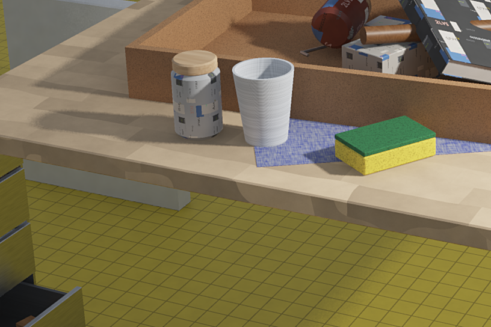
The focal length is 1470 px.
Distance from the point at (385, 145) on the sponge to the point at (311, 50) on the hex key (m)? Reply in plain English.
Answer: It comes to 0.42 m.
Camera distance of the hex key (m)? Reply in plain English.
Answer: Its depth is about 2.18 m.
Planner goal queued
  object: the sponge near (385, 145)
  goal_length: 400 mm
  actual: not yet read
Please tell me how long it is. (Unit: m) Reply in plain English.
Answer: That's around 0.12 m.
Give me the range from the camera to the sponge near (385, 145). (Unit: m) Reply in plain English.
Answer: I'd estimate 1.79 m.
